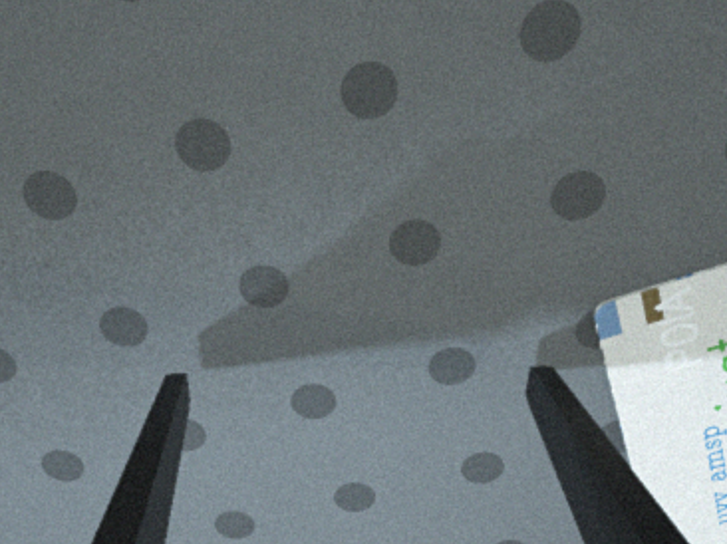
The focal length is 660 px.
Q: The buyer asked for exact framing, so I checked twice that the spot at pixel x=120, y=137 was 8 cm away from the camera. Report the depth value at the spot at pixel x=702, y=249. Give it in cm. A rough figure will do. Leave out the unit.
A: 9
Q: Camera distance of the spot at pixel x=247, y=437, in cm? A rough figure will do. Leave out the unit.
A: 11
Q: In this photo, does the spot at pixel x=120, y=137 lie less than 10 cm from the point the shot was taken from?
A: Yes.
